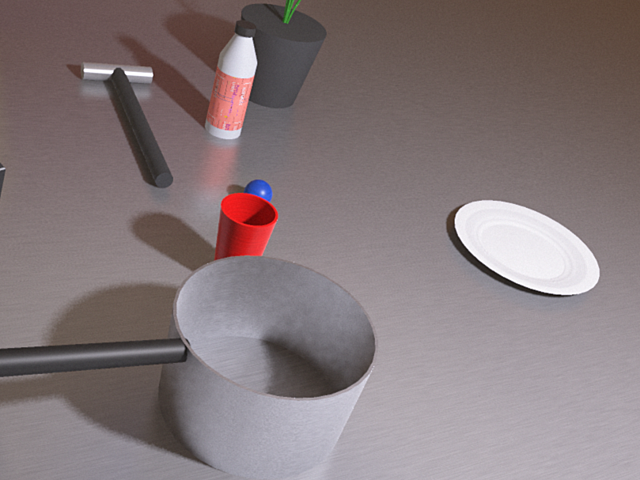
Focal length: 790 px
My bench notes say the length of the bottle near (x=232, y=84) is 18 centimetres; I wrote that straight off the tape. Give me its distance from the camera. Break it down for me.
Real span ≈ 18.0 cm (from the question)
Edge pixels: (221, 138), (246, 20)
Apparent span = √((246 - 221)² + (138 - 20)²) = 121 px
Depth = focal length × real span / apparent span = 790 × 18.0 / 121 = 117.5 cm
